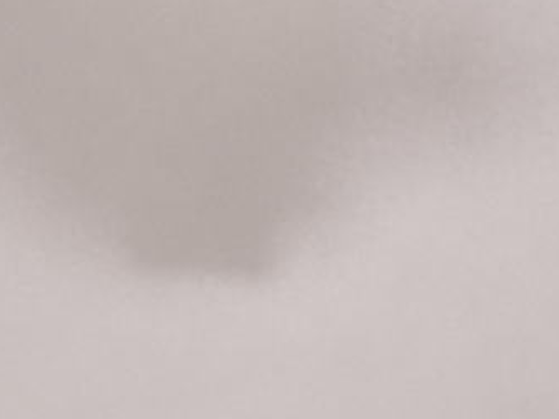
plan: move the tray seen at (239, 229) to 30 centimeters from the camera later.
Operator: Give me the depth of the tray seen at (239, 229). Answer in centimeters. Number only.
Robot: 14.7
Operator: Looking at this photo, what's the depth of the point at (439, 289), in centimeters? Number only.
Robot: 15.4
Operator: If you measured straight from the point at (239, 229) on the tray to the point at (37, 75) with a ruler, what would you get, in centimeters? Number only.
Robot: 4.6
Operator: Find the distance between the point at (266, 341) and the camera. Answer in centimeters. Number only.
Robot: 15.9
